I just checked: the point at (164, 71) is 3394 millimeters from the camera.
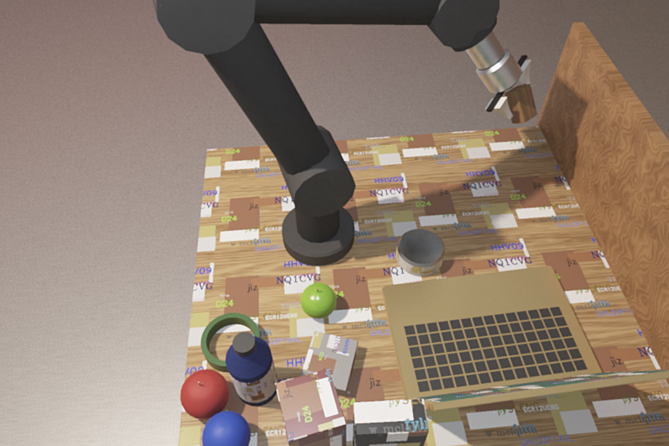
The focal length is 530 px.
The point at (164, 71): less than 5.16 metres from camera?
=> Yes
